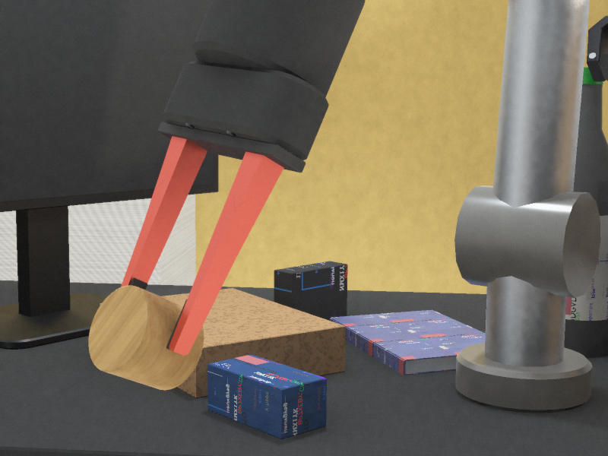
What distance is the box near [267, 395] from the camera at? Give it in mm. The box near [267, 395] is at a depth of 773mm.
The camera is 773mm from the box near [267, 395].
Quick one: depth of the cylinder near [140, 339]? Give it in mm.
Depth: 464mm.
